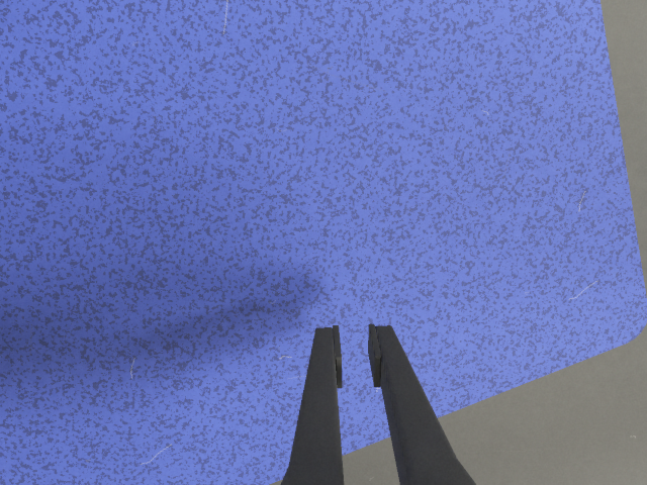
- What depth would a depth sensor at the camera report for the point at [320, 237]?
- 16.6cm
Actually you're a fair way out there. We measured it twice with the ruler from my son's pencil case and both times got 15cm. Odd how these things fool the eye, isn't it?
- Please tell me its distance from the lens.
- 15cm
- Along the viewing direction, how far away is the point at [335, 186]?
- 14.7cm
